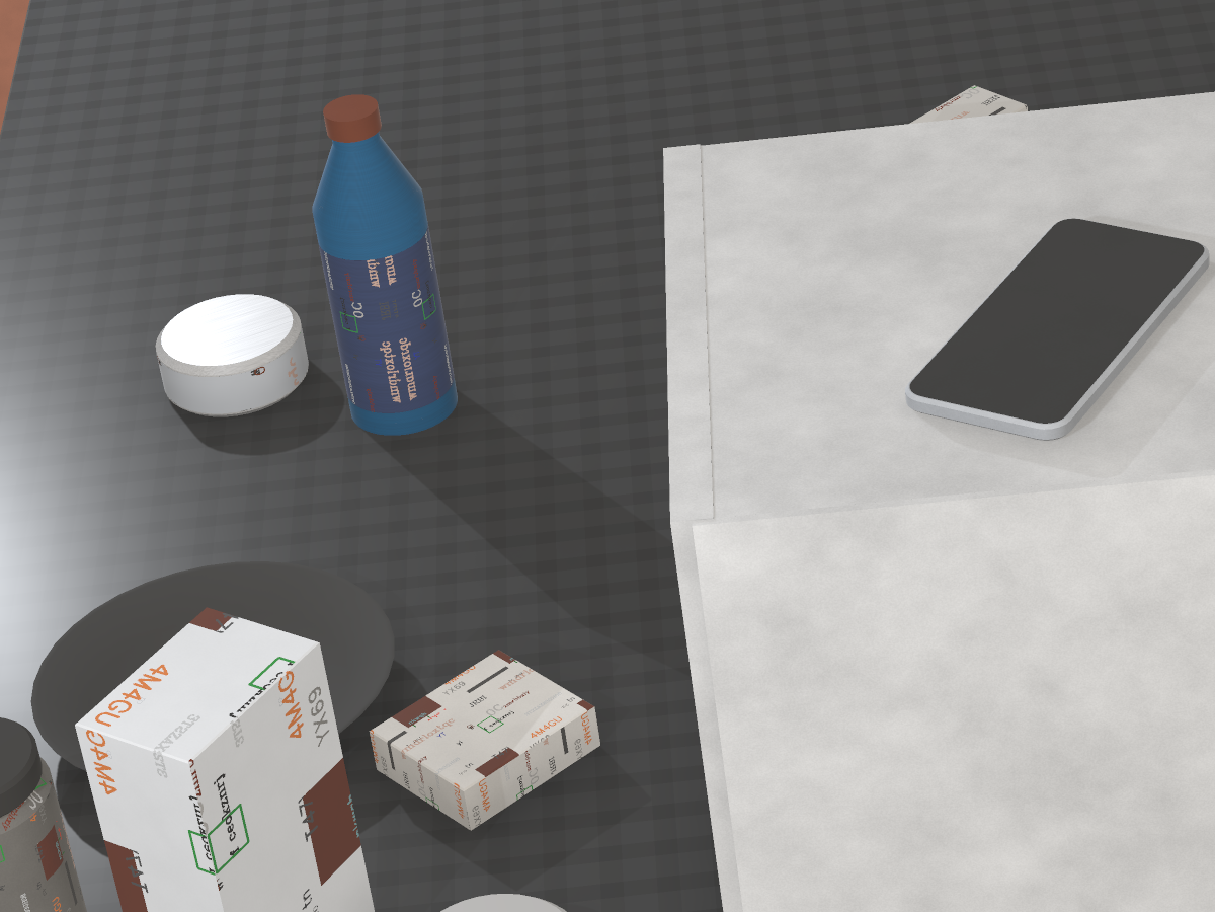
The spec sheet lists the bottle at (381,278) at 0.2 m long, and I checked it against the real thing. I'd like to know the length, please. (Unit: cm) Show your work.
True size = 20.0 cm, as given
There's nothing to calculate: the length is 20.0 cm.
